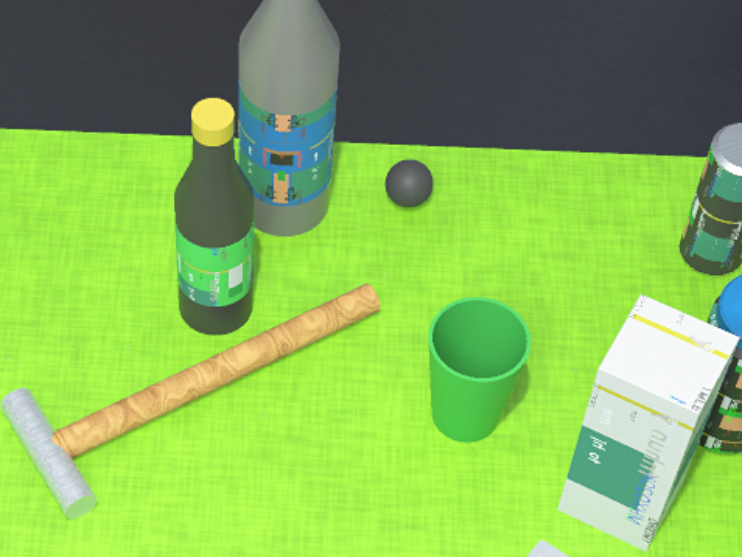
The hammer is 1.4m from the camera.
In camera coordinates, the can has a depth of 1.4m.
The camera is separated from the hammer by 1.4m.
